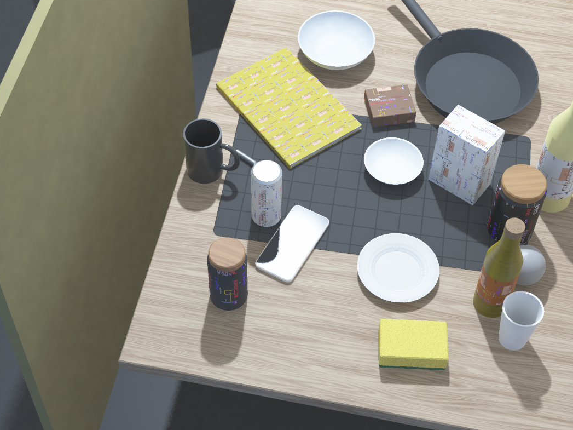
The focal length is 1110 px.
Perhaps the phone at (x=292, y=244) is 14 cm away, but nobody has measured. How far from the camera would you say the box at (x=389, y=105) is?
212 cm

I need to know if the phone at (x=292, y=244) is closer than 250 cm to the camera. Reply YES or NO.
YES

